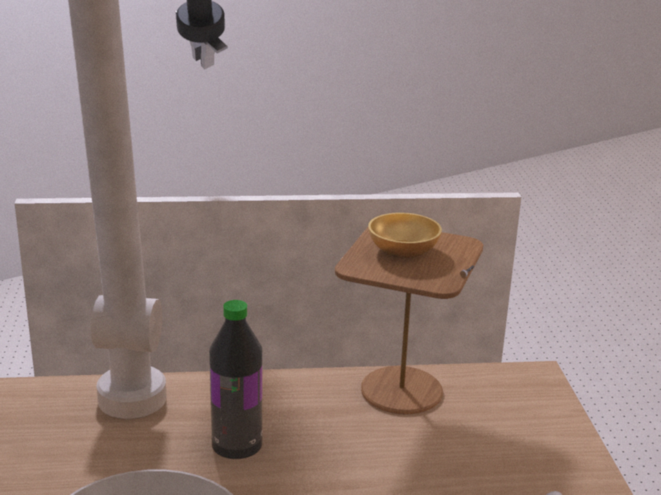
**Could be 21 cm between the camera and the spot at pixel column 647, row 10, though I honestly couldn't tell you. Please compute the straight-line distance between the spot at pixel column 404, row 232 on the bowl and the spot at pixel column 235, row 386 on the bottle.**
33.2 cm.

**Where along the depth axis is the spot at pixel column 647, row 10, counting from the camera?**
495.5 cm.

